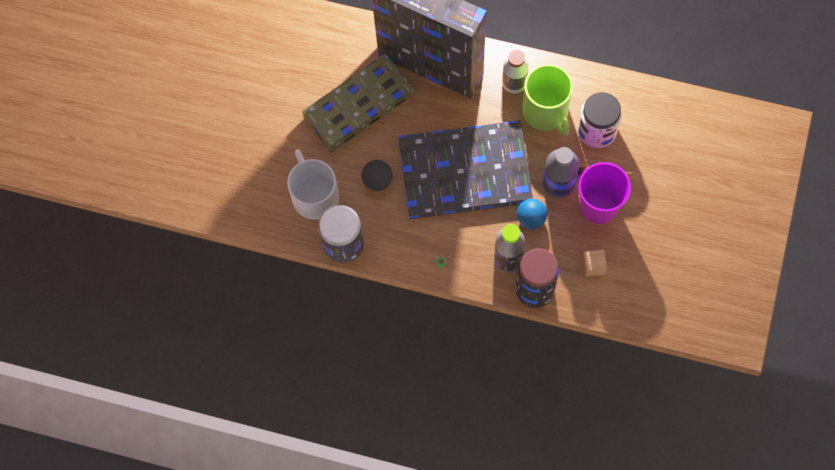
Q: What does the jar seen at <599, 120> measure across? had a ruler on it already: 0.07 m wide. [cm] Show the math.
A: Physical size ≈ 7.0 cm (from the question)
So the width is 7.0 cm.
